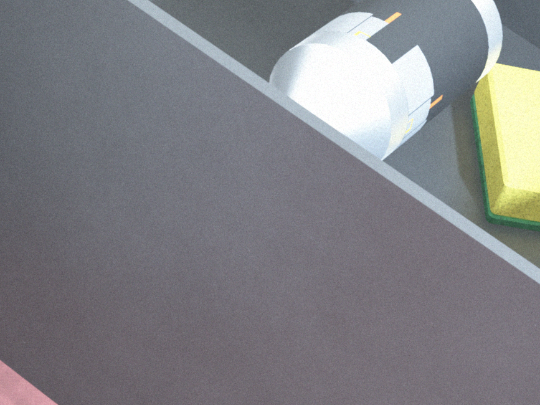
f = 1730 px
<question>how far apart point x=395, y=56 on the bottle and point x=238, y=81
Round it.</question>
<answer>~0.21 m.</answer>
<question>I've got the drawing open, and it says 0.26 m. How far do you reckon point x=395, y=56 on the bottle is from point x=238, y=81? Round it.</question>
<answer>0.26 m.</answer>
